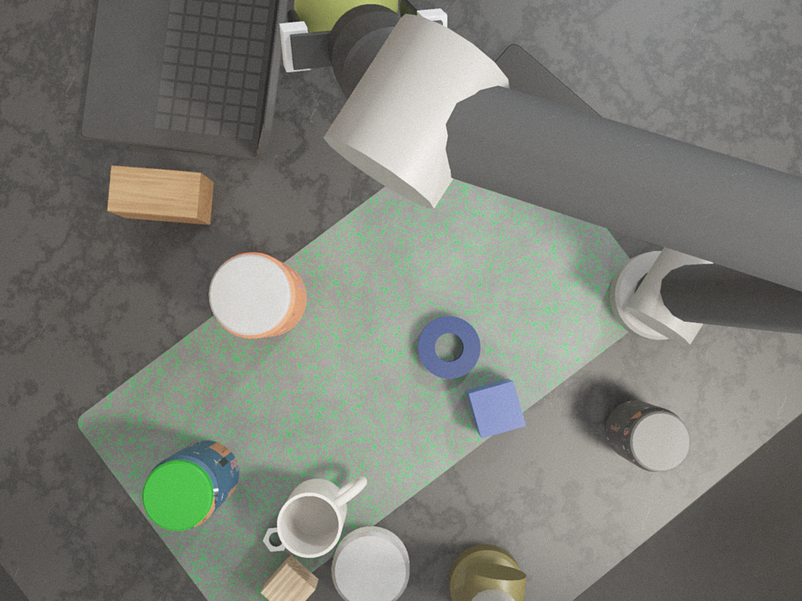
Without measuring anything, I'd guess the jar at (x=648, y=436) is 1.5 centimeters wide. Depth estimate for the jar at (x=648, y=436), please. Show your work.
Real size ≈ 6.5 cm
Edges: (638, 466), (658, 406)
Size in pixels = √((658 − 638)² + (466 − 406)²) = 63 px
Focal length ≈ 930 px
Depth = focal length × real size / size in pixels = 930 × 6.5 / 63 = 96.0 cm
